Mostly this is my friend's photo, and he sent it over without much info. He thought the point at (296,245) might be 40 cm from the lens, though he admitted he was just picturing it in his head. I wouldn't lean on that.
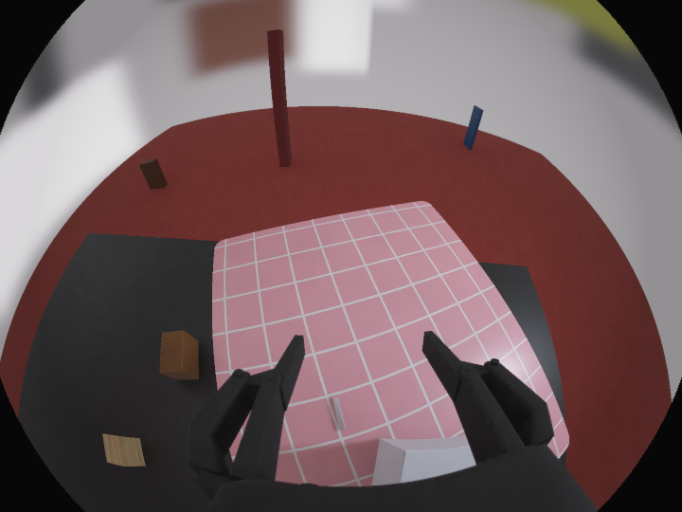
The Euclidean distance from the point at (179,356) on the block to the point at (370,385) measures 21.5 cm.
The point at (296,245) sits 34.4 cm from the camera.
